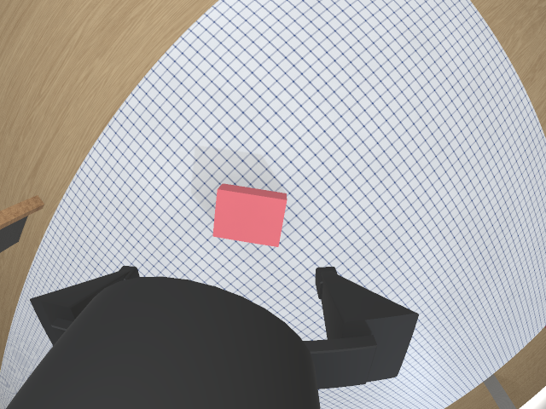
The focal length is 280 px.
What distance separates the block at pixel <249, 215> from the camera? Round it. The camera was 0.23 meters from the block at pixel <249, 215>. 0.23 meters.
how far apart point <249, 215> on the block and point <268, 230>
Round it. Straight line: 0.02 meters.
